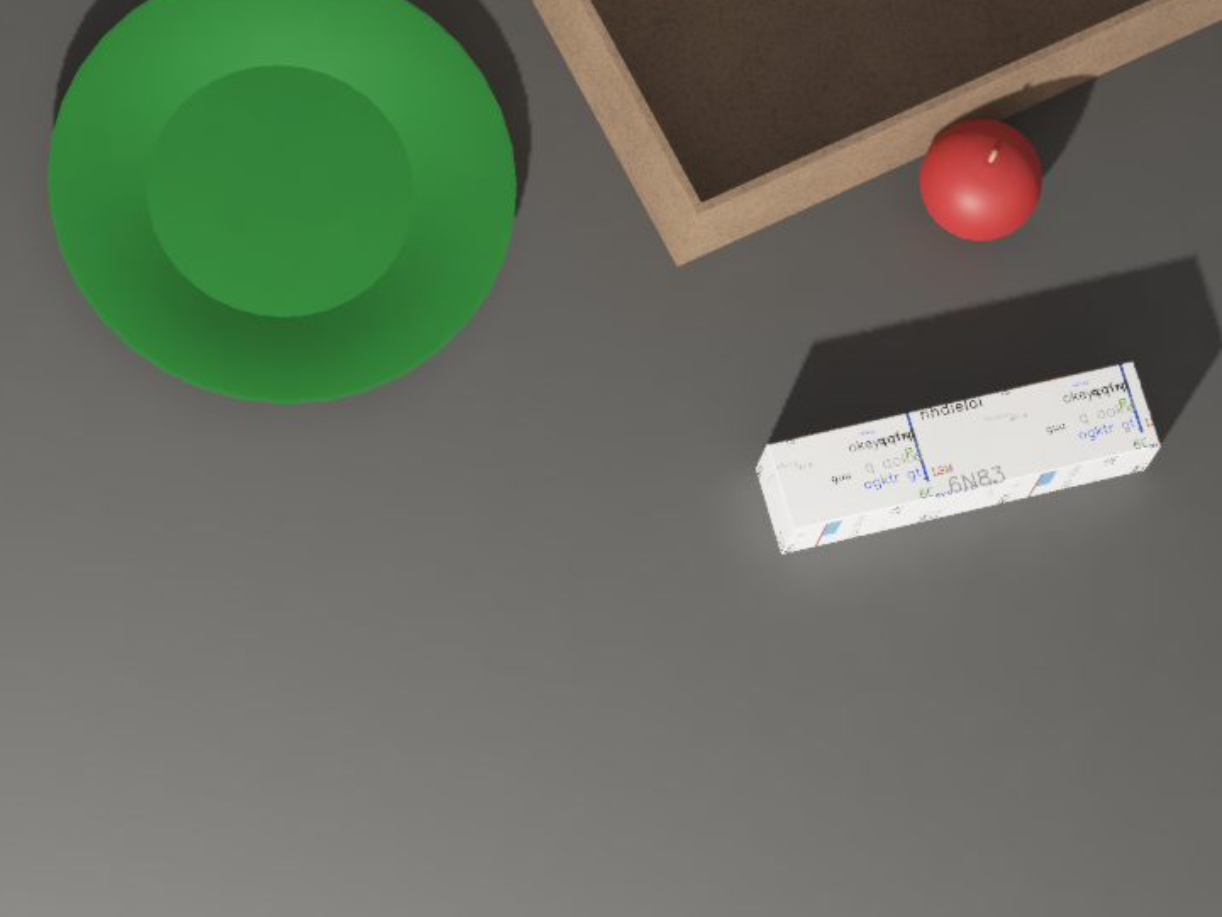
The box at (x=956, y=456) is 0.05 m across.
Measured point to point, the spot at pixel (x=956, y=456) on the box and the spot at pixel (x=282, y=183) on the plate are 0.34 m apart.
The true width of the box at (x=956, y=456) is 0.05 m.
